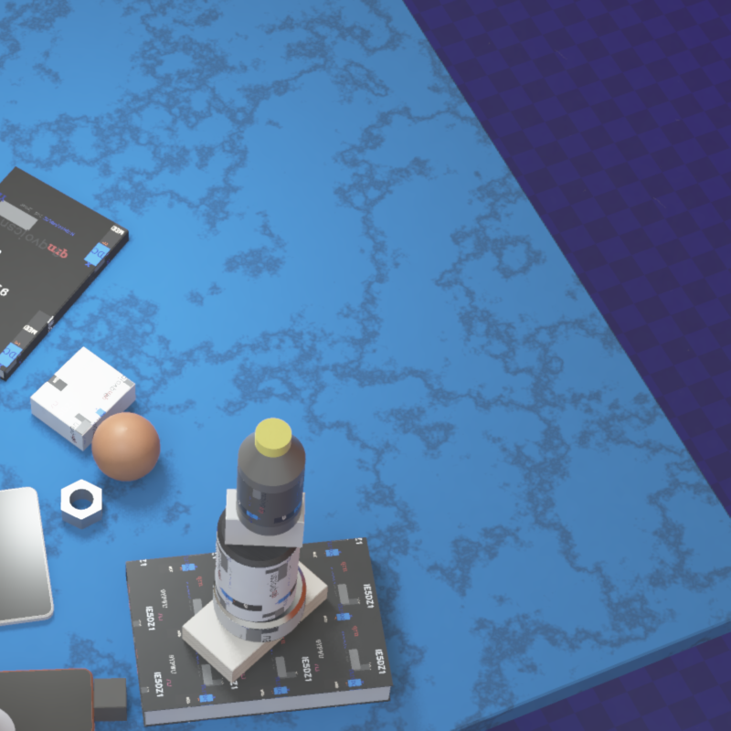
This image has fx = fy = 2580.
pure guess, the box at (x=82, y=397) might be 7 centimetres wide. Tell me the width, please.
roughly 9 centimetres
